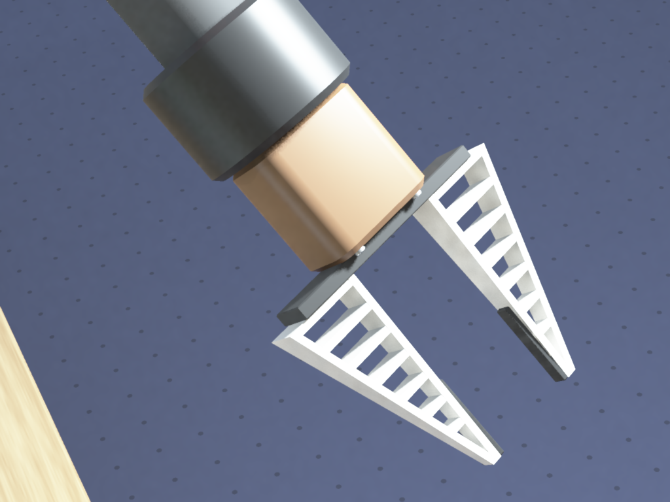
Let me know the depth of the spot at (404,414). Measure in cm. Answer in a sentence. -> The distance between the lens and the spot at (404,414) is 52.6 centimeters.
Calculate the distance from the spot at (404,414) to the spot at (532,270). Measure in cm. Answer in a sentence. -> Between the spot at (404,414) and the spot at (532,270), the distance is 8.1 centimeters.
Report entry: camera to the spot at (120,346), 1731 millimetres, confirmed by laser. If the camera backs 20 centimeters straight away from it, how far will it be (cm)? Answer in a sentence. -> That comes to 193.1 centimeters.
